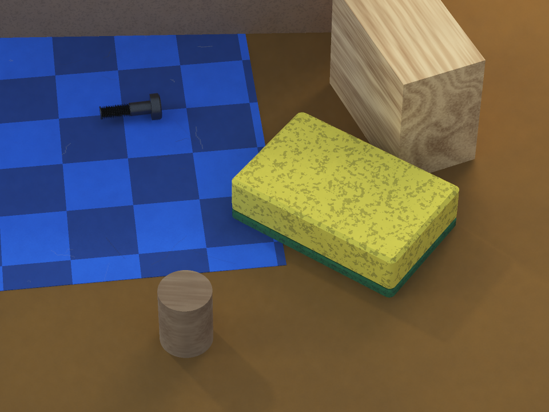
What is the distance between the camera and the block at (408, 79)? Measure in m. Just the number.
1.122
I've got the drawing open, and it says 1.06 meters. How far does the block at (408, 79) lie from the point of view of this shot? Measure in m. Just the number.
1.06
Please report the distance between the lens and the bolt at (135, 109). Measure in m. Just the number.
1.131
